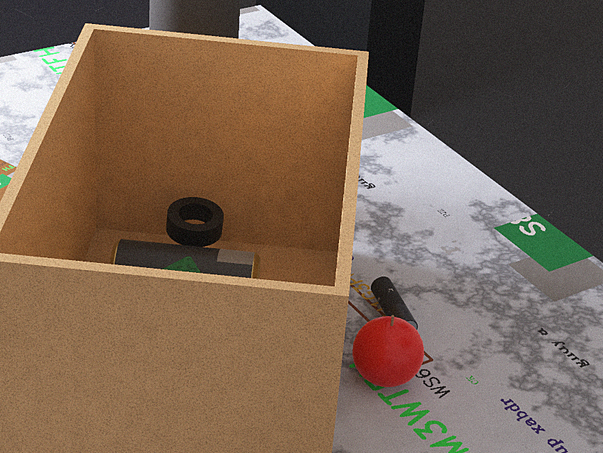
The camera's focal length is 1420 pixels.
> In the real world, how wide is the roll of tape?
Looks like 0.05 meters.
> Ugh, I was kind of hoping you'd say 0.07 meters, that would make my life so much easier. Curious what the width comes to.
0.05 meters
